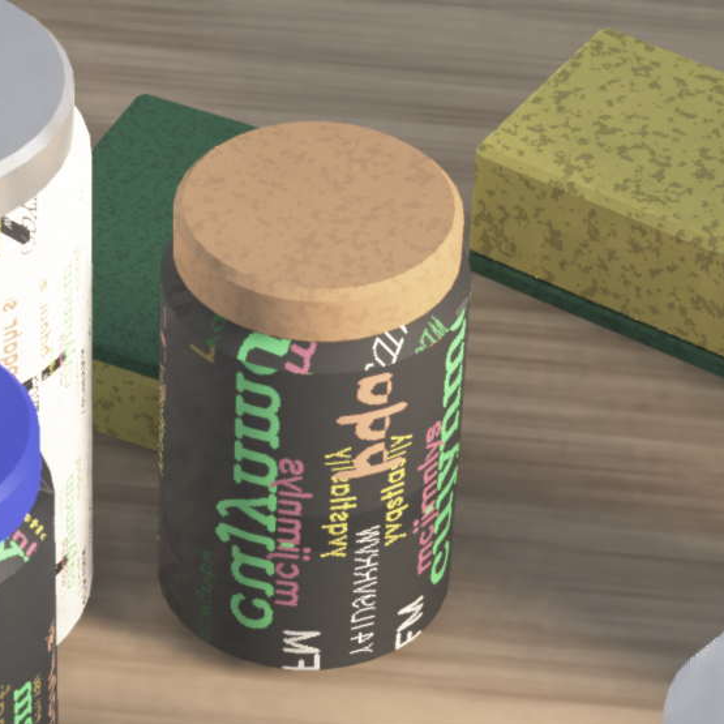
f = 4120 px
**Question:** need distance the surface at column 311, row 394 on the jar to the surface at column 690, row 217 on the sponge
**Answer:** about 0.17 m

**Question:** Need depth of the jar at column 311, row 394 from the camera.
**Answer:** about 0.905 m

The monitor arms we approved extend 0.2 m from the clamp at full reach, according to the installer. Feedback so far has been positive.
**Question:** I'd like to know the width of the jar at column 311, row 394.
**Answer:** about 0.069 m

